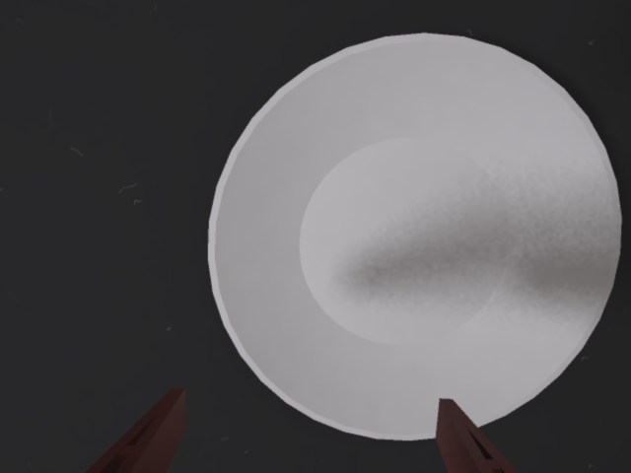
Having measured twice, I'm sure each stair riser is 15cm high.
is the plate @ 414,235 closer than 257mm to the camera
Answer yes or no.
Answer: Yes.
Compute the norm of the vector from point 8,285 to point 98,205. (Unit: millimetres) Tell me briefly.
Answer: approx 62mm
